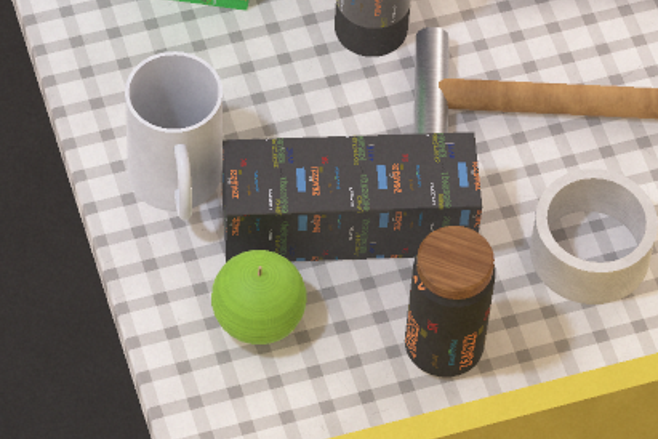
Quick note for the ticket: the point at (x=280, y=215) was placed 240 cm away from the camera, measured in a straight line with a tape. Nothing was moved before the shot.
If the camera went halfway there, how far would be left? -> Going by the figure you gave, it's 120 cm.
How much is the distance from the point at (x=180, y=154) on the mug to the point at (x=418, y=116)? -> 22 cm
